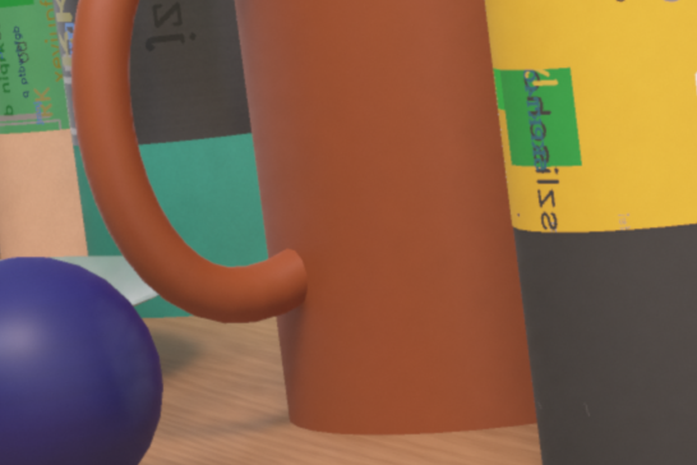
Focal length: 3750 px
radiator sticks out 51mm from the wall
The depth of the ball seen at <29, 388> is 584mm.
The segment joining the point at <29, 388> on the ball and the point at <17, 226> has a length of 373mm.
